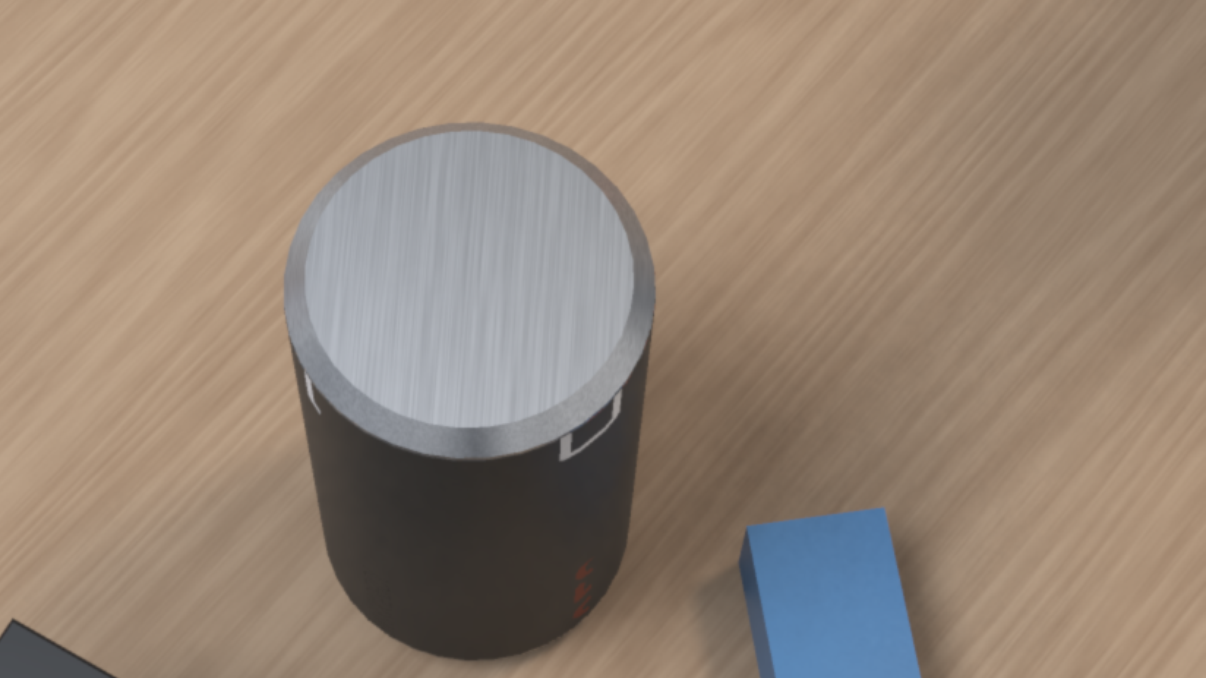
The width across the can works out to 6cm.
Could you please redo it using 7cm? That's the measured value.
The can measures 7cm across.
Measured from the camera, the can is 53cm away.
